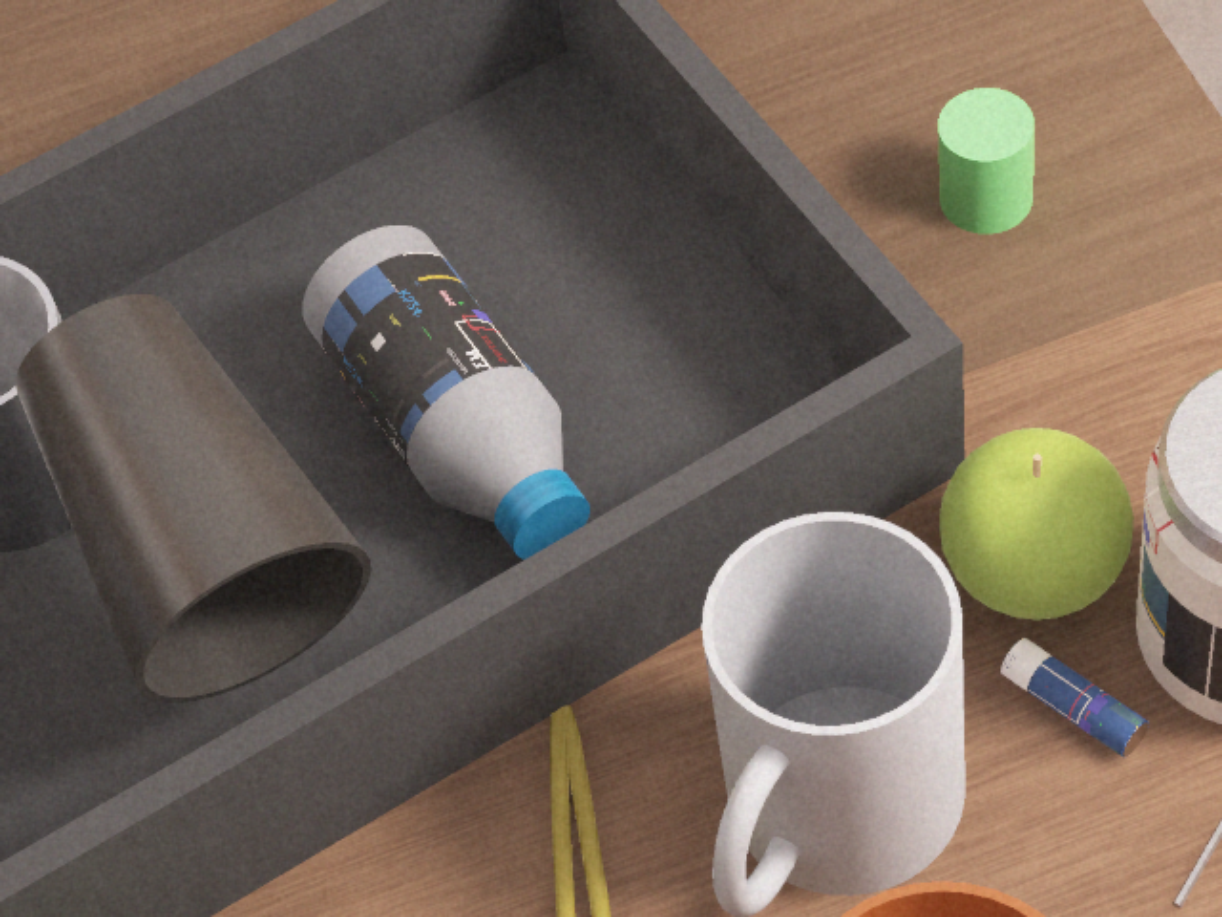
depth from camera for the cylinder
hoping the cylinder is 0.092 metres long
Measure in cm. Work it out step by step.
True size ≈ 5.3 cm
Edge pixels: (986, 88), (986, 234)
Apparent size = 234 − 88 = 146 px
Focal length ≈ 3050 px
Depth = focal length × true size / apparent size = 3050 × 5.3 / 146 = 110.7 cm
